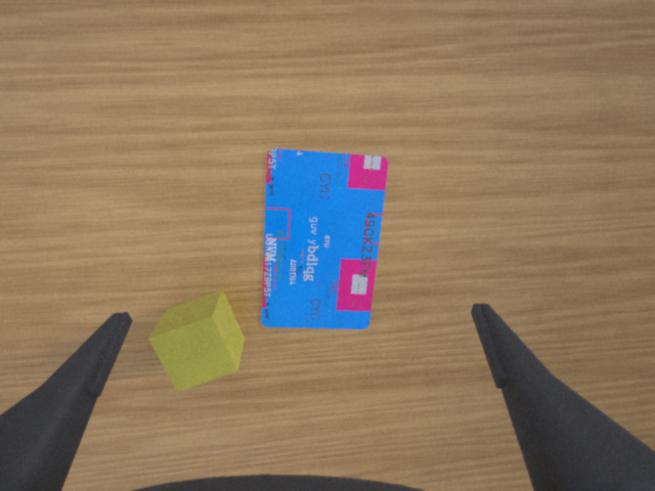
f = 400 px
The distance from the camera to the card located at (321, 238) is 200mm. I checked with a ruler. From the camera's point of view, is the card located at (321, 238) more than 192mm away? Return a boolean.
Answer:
true
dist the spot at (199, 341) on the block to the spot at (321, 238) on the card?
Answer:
I get 74mm.
